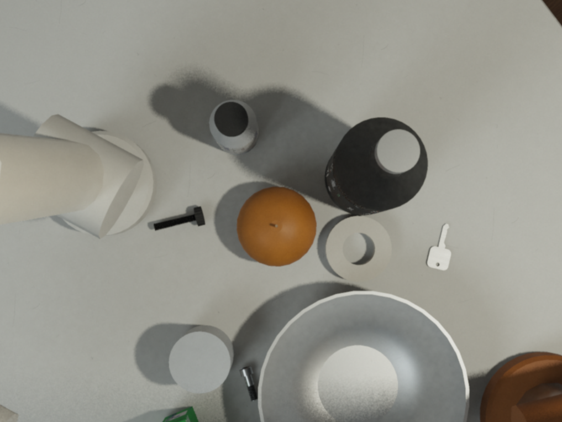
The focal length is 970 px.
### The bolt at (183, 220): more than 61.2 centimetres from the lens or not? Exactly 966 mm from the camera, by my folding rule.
Yes.

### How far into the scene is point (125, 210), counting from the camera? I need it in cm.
Roughly 94.3 centimetres.

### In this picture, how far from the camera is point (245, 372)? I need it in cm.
Roughly 96.1 centimetres.

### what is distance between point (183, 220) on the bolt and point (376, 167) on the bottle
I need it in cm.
Roughly 30.6 centimetres.

